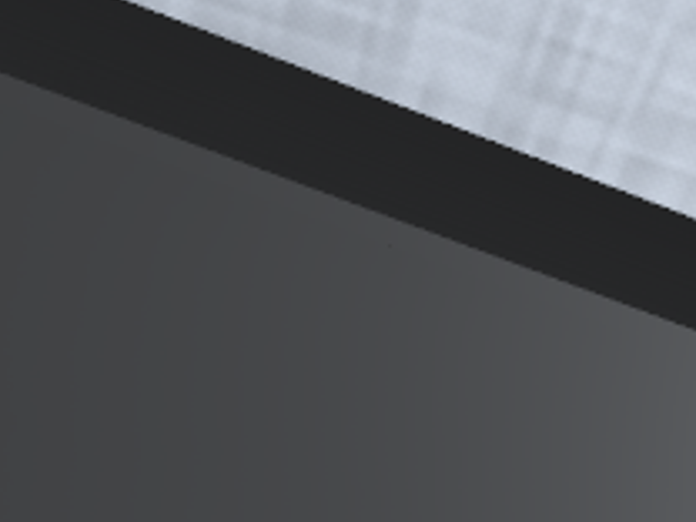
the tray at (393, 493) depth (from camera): 133 millimeters
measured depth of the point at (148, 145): 94 millimeters
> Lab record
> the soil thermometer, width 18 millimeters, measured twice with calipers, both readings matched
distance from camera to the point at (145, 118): 93 millimeters
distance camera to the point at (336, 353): 121 millimeters
